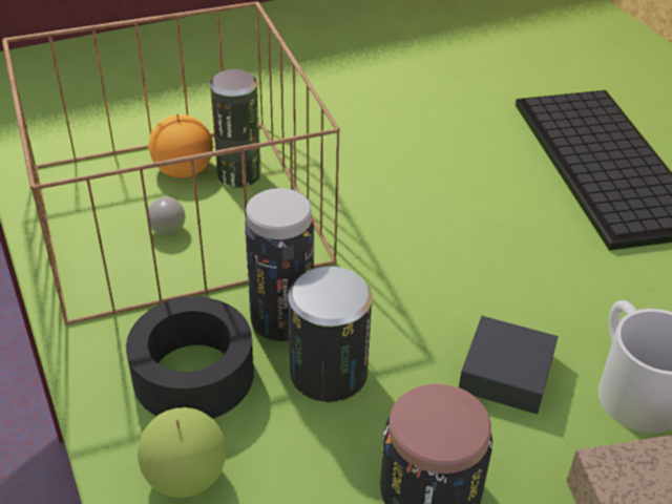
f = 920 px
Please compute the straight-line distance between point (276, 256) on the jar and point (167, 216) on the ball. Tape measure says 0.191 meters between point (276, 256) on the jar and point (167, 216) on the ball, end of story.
0.191 meters
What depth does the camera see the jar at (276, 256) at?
about 0.733 meters
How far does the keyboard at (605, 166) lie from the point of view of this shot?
about 0.983 meters
